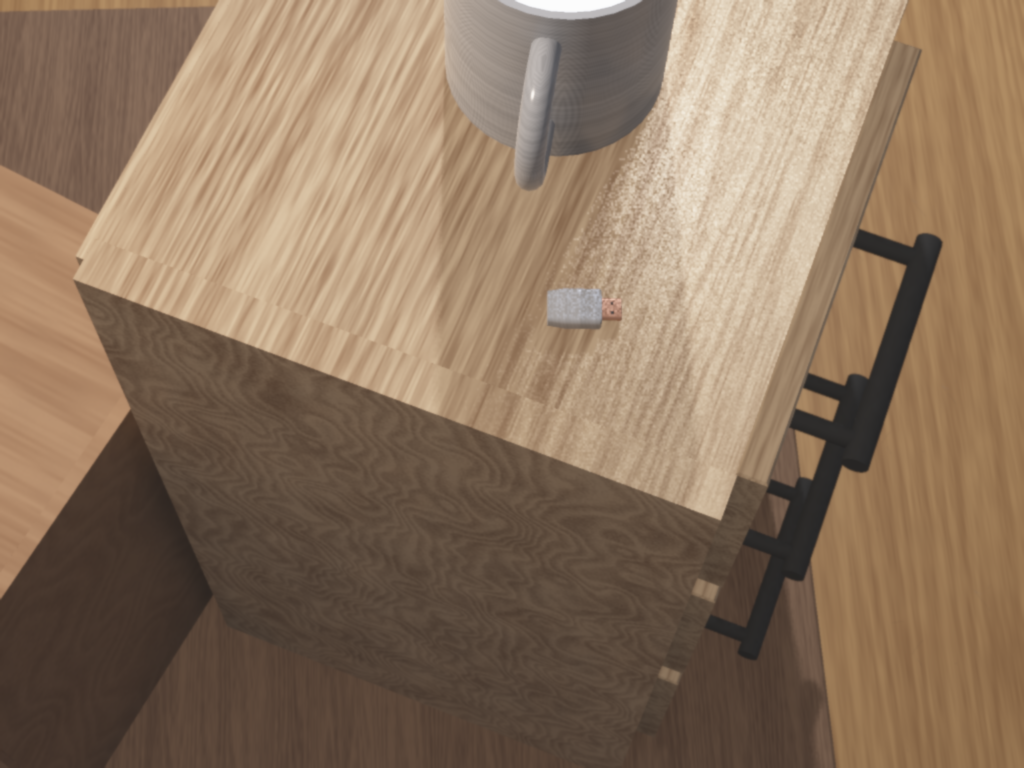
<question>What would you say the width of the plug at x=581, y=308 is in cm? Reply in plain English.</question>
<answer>Looks like 1.4 cm.</answer>
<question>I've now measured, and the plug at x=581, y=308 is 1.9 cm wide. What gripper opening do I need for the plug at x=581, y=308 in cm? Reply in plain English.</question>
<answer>1.9 cm</answer>
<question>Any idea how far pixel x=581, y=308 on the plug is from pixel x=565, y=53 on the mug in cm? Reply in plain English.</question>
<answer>It comes to 11.9 cm.</answer>
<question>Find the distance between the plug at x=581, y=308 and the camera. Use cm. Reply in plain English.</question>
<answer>The depth is 81.7 cm.</answer>
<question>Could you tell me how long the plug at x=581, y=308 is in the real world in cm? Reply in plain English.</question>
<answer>3.5 cm.</answer>
